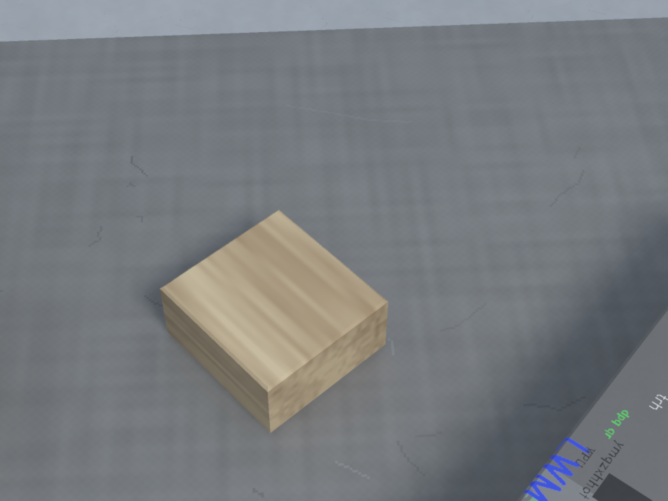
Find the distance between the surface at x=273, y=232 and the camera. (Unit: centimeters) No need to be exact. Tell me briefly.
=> Around 31 centimeters.
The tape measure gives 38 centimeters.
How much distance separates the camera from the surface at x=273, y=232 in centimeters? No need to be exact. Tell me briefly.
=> 38 centimeters.
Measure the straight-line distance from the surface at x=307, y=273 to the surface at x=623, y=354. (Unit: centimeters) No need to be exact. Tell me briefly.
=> I get 11 centimeters.
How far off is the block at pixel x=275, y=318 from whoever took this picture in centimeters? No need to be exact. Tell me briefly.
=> Depth: 36 centimeters.
